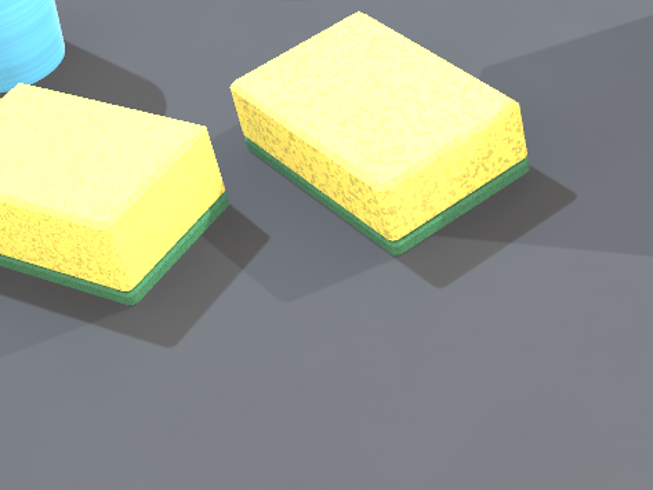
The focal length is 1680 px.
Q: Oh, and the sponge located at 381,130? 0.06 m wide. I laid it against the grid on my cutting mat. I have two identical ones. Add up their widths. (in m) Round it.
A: 0.12
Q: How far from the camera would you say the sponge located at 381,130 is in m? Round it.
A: 0.52
